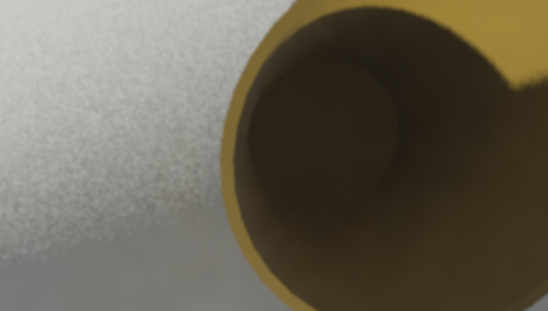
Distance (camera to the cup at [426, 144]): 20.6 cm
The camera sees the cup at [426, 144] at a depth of 20.6 cm.
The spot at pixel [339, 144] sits 22.1 cm from the camera.
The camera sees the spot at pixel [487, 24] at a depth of 15.4 cm.
